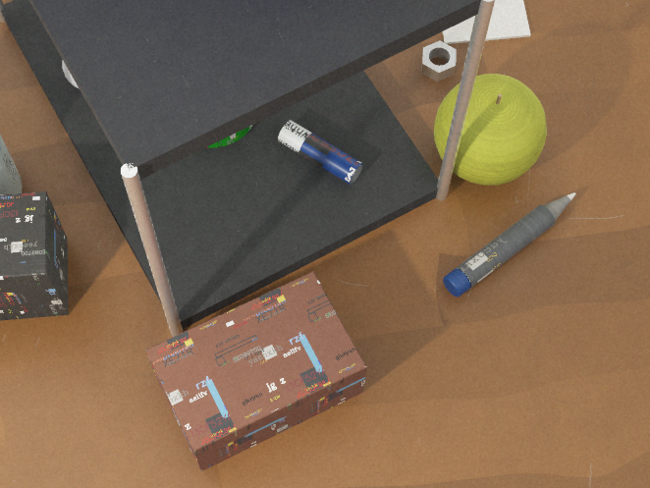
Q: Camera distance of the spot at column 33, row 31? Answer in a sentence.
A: Measured from the camera, the spot at column 33, row 31 is 92.7 cm away.
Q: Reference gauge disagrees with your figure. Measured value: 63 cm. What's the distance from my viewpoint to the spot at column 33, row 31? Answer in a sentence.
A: The range from the camera to the spot at column 33, row 31 is 63 cm.
